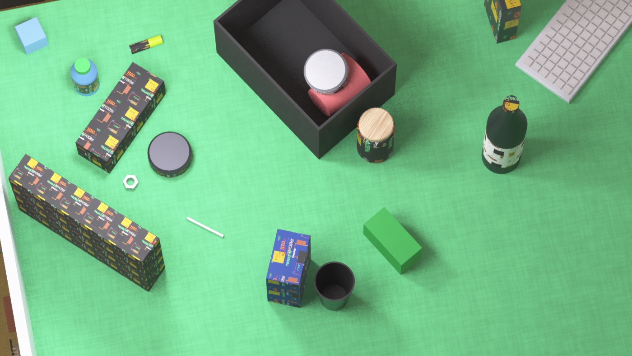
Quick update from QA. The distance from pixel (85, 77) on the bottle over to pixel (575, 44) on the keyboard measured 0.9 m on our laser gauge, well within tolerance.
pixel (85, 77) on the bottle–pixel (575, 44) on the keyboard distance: 0.9 m
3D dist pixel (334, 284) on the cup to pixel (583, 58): 0.6 m
